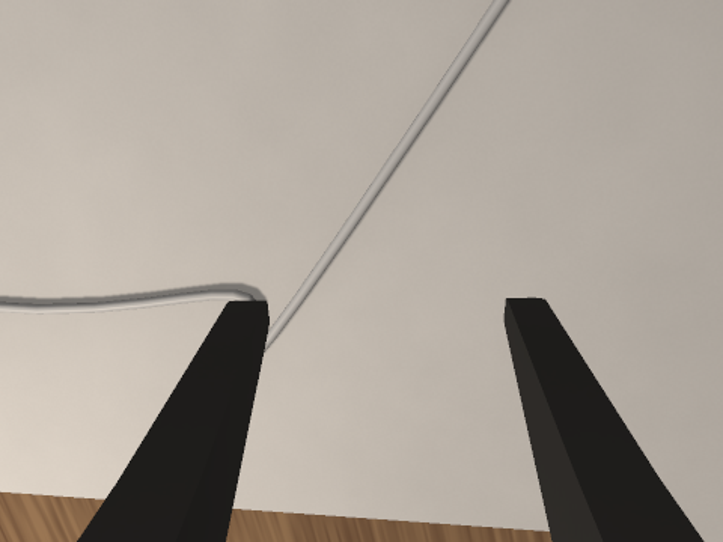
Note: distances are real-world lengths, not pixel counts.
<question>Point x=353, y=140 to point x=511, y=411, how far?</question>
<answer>93 mm or so.</answer>
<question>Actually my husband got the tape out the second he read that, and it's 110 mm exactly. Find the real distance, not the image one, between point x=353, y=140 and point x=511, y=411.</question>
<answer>The answer is 110 mm.</answer>
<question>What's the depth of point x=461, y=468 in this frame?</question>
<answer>240 mm from the camera.</answer>
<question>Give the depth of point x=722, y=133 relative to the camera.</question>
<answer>Depth: 188 mm.</answer>
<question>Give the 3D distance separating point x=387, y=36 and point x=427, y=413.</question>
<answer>I get 130 mm.</answer>
